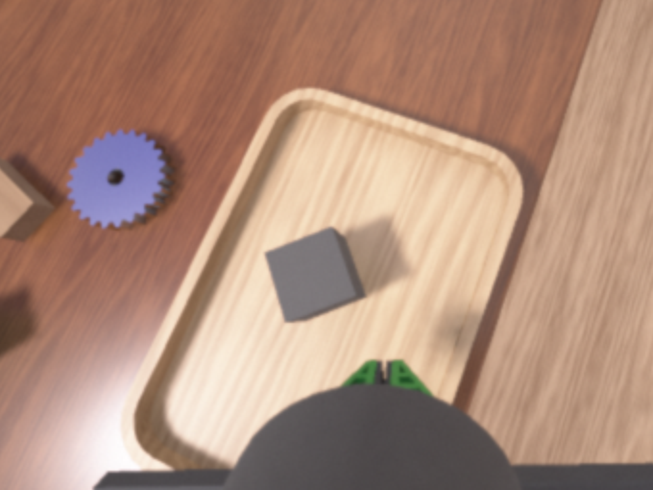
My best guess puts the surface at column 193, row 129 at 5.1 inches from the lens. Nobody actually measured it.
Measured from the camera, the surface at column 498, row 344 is 31.8 inches away.
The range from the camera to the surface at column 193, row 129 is 10.1 inches.
